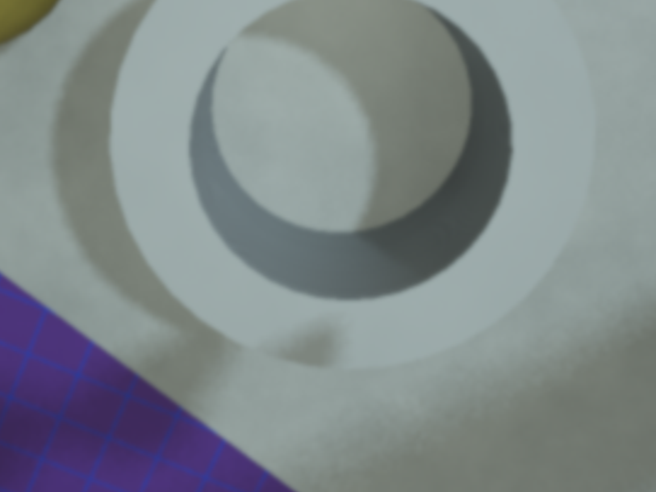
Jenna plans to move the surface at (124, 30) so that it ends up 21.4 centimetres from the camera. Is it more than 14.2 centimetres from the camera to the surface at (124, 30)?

yes

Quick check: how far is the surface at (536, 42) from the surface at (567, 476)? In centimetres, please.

About 16 centimetres apart.

